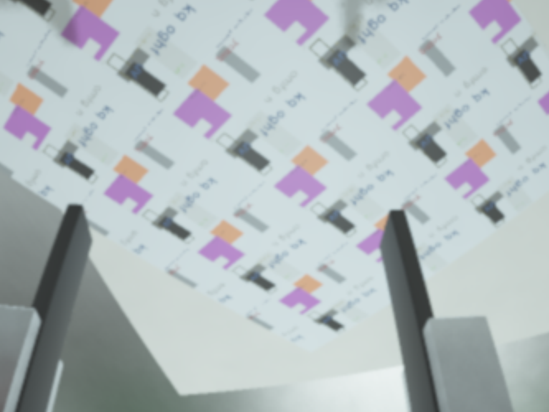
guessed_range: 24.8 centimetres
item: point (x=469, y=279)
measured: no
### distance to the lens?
About 27.8 centimetres

